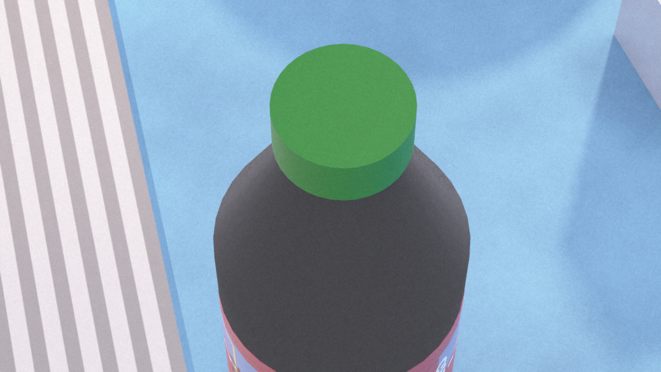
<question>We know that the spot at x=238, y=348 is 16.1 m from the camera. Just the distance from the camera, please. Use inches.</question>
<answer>That 16.1 m doesn't fit this picture. I'd estimate 16.1 inches.</answer>
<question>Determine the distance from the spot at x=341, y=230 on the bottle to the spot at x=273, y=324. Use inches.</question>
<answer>1.3 inches.</answer>
